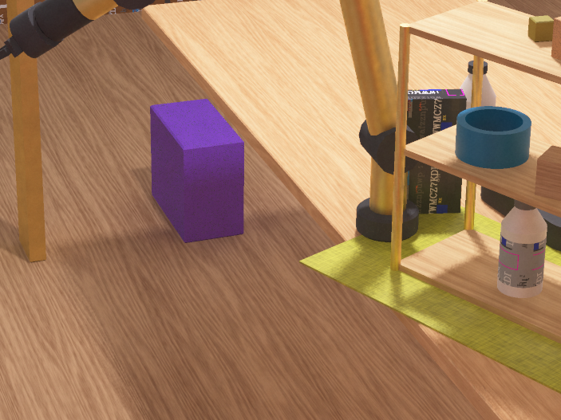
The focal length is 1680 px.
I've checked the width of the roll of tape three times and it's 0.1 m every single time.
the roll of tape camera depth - 2.27 m
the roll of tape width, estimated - 0.1 m
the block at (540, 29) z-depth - 2.22 m
